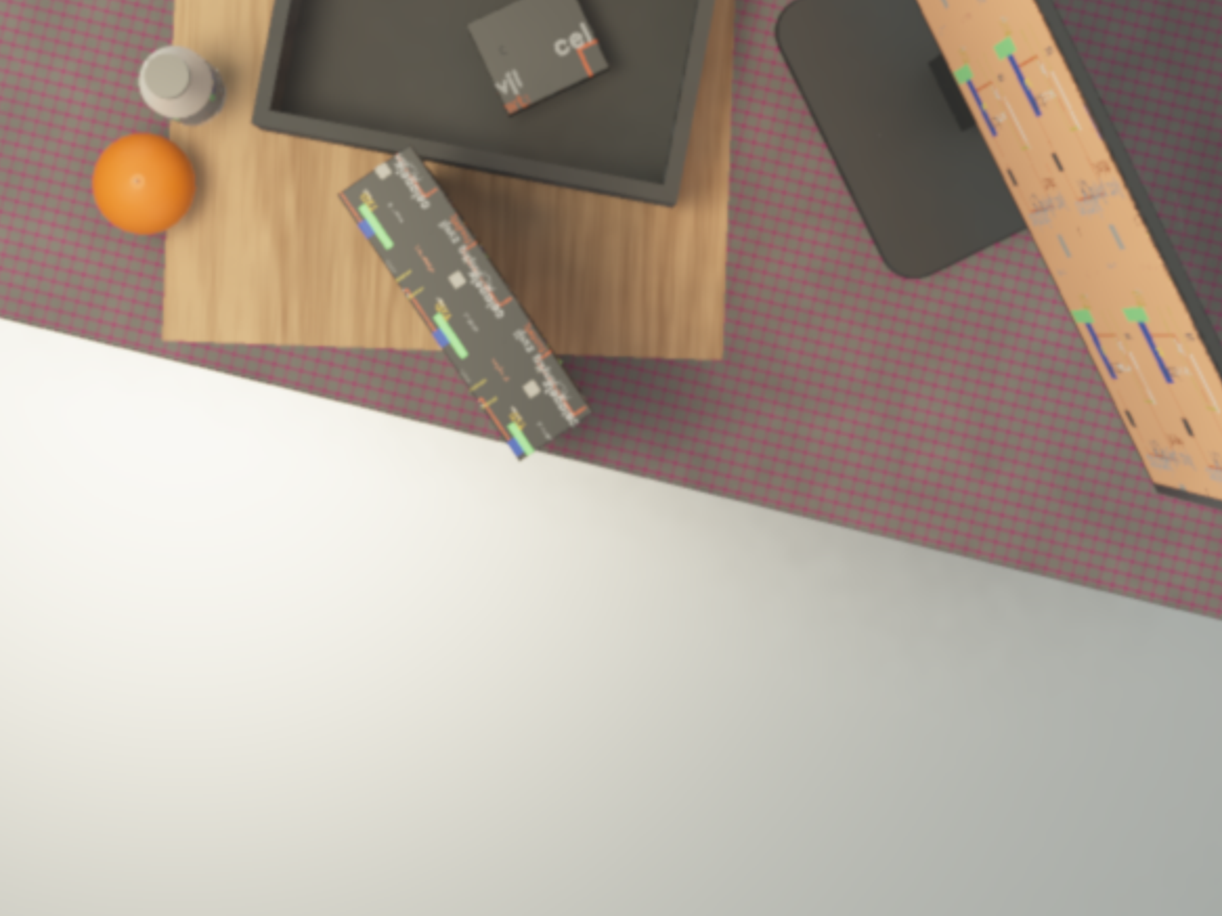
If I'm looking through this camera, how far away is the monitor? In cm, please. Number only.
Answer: 183
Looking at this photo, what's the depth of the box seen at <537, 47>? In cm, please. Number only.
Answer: 209
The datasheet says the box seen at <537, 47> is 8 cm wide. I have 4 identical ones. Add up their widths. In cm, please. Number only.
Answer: 32
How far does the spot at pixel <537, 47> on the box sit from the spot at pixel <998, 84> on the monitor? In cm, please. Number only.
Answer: 40
